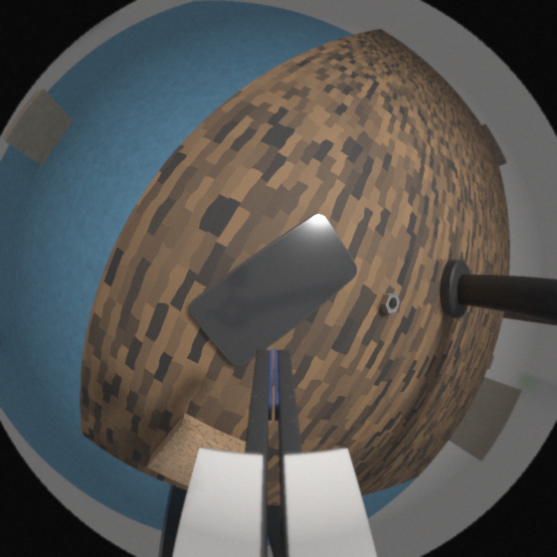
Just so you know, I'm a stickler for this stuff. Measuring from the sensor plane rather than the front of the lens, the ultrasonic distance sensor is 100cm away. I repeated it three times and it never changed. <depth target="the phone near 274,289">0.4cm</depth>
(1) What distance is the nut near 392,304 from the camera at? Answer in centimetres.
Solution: Around 18.3cm.
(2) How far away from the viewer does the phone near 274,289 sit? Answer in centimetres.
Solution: I think there's been a mix-up: it looks like 15.2cm, not 0.4cm.
